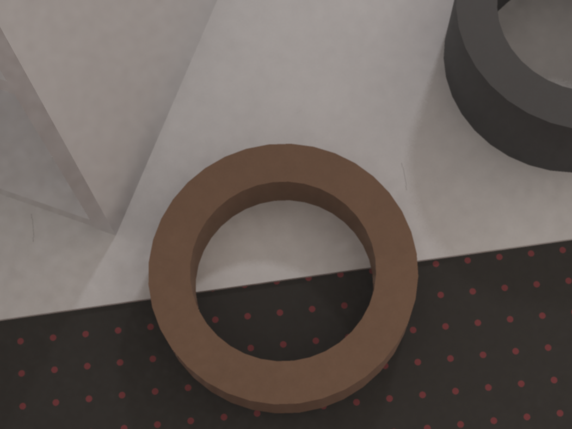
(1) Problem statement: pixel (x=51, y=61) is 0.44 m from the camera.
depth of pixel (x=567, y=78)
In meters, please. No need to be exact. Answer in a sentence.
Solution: Pixel (x=567, y=78) is at a depth of 0.63 m.
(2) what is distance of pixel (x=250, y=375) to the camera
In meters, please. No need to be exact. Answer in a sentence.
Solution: Seen from the camera, pixel (x=250, y=375) lies at a depth of 0.55 m.
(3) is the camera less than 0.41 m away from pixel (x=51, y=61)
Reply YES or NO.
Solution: NO
